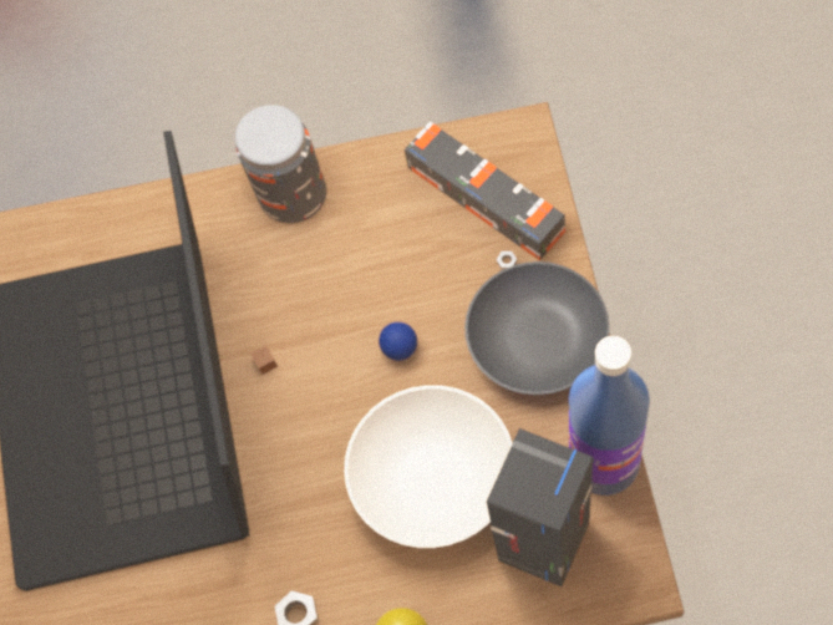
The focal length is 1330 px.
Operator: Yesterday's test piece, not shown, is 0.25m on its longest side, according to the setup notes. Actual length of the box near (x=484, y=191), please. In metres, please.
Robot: approximately 0.2m
